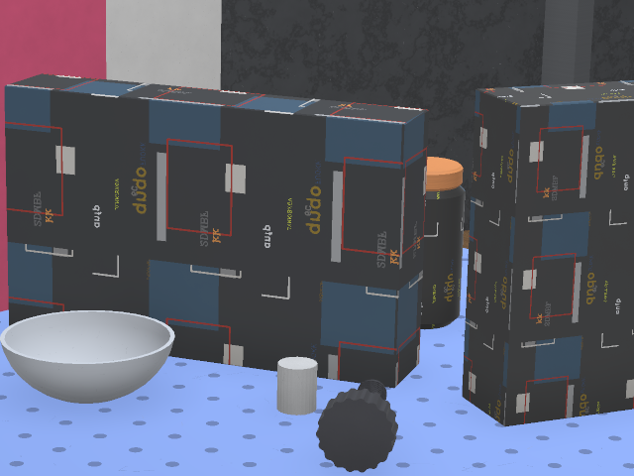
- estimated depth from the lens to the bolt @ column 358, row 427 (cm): 114
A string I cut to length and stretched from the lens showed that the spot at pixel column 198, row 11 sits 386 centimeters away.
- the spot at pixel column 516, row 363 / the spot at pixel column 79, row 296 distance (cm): 34
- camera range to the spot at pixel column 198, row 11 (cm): 386
